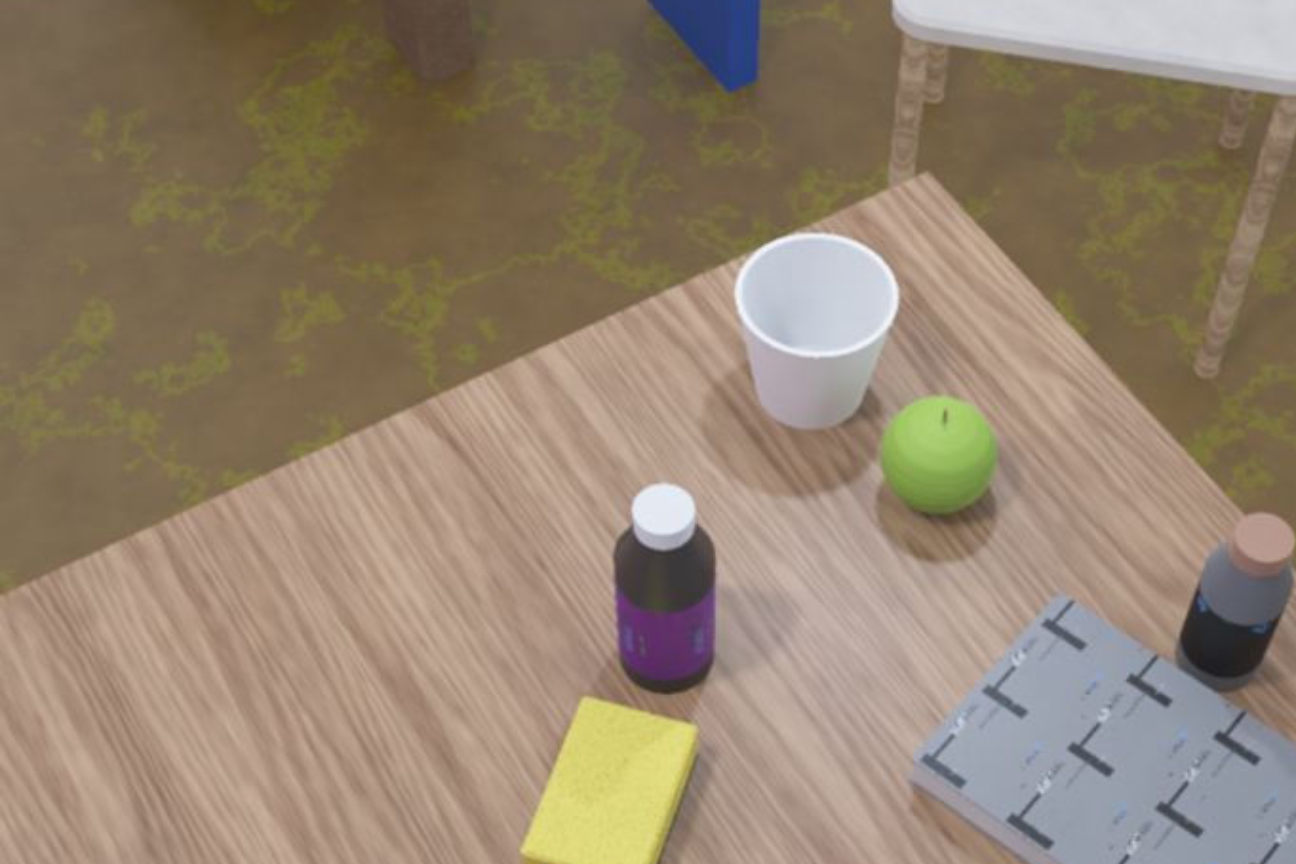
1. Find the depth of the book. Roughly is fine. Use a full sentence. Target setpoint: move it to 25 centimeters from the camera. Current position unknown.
The camera is separated from the book by 106 centimeters.
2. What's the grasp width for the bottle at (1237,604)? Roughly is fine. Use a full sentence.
In reality, the bottle at (1237,604) is 4 centimeters wide.
